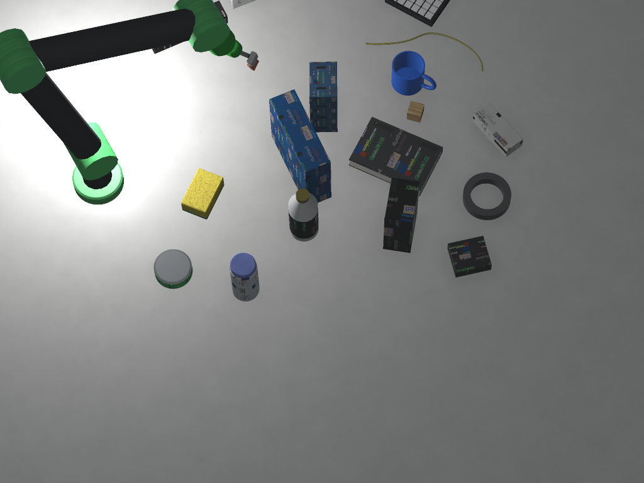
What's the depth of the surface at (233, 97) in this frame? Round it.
approximately 4.6 meters

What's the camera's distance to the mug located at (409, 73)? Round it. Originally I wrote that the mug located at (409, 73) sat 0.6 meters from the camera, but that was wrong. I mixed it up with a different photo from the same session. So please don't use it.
approximately 4.6 meters

